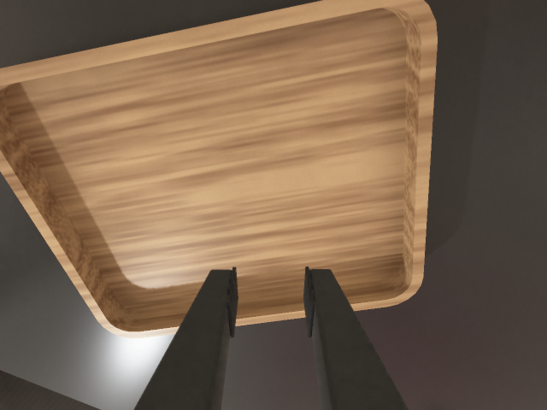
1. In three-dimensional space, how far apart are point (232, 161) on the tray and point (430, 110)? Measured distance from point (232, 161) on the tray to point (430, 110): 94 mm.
94 mm
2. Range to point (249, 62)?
145 mm
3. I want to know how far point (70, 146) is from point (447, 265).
225 mm
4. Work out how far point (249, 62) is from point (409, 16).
66 mm
